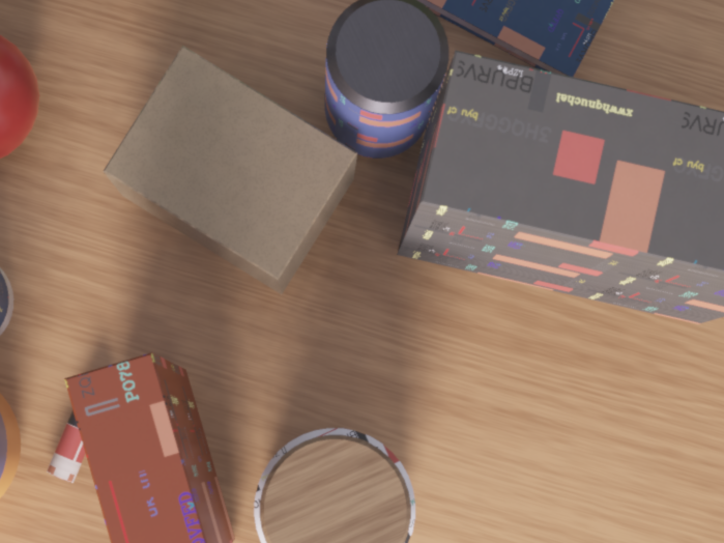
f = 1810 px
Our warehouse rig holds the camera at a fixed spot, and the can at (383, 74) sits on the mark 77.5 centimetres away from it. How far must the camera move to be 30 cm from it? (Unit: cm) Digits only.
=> 47.5
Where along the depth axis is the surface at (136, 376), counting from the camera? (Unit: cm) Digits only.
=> 70.6
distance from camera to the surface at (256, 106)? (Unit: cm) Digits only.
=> 81.9
